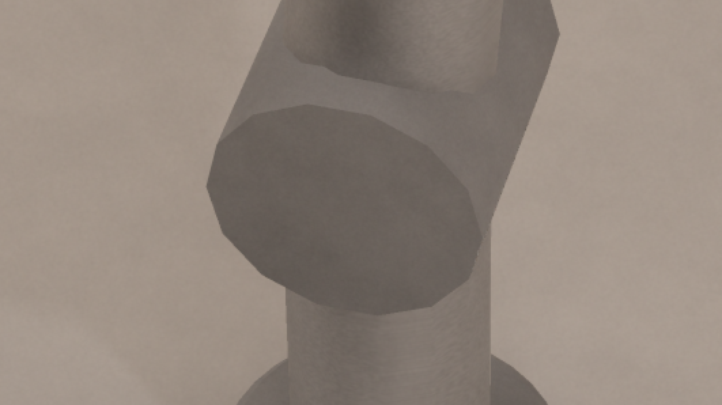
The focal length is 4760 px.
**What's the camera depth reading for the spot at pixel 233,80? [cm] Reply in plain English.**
The camera is 177 cm from the spot at pixel 233,80.

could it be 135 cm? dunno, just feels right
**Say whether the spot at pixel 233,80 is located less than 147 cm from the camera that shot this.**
No

